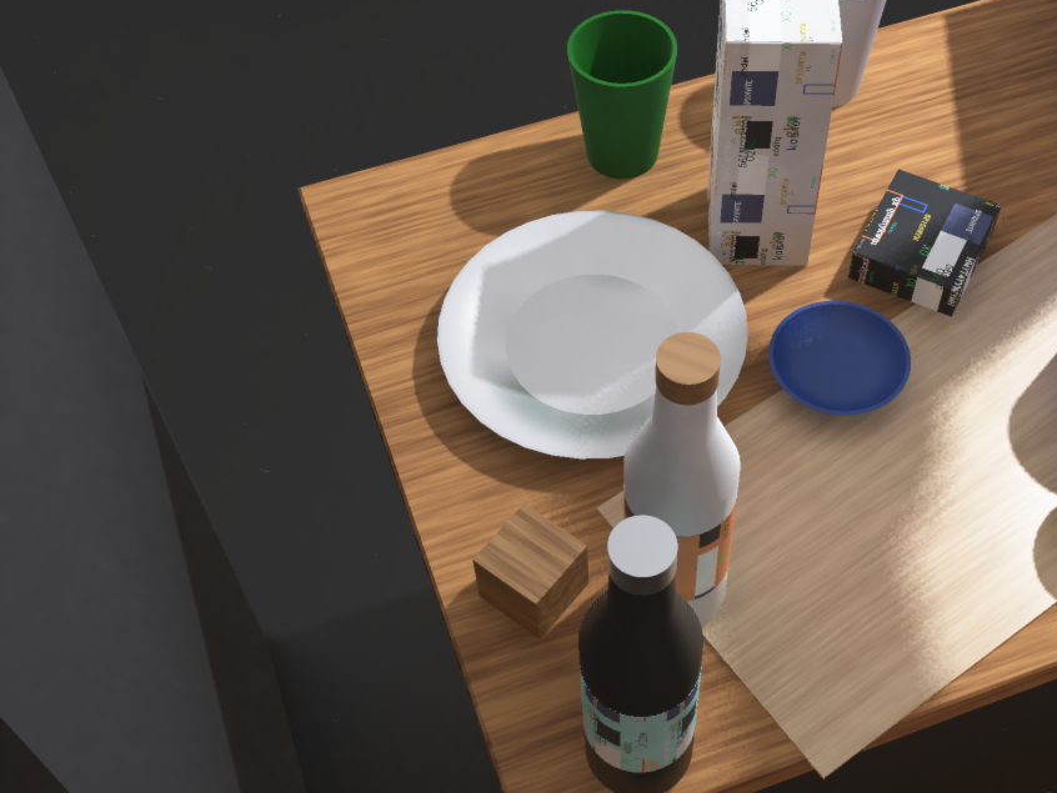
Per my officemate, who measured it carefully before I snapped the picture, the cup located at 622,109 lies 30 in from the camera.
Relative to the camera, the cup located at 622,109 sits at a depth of 30 in.
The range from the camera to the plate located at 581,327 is 29.7 in.
